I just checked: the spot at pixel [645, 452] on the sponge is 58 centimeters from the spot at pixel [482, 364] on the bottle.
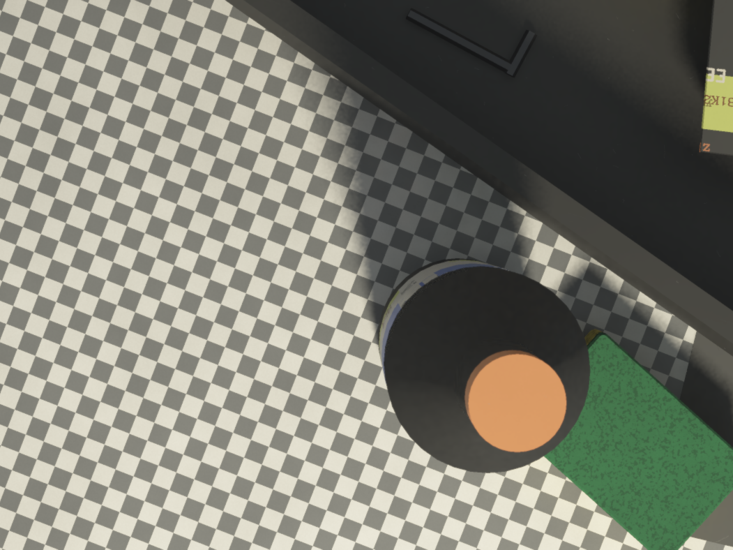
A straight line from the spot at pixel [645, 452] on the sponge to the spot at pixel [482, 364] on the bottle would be 58 centimeters long.
